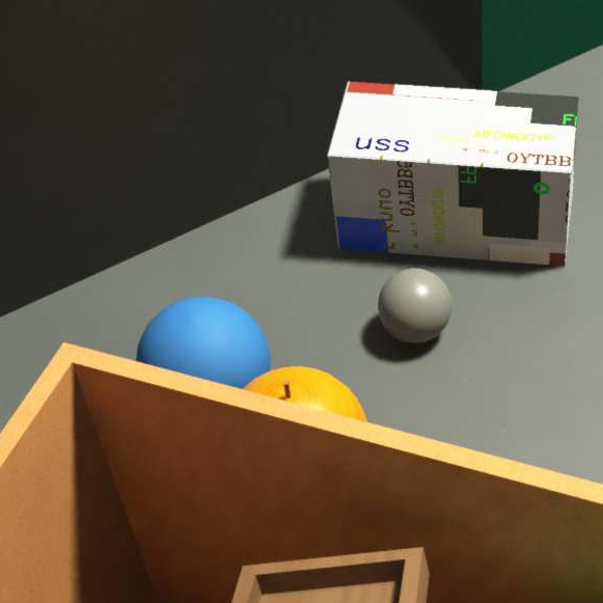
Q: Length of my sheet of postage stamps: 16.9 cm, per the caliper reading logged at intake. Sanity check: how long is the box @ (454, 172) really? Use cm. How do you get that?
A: Distance from the camera ≈ 73.5 cm
Opposite edges: (329, 165), (572, 181)
Apparent size = √((572 − 329)² + (181 − 165)²) = 244 px
Focal length ≈ 1370 px
Physical size = distance from the camera × apparent size ÷ focal length = 73.5 × 244 ÷ 1370 = 13.1 cm
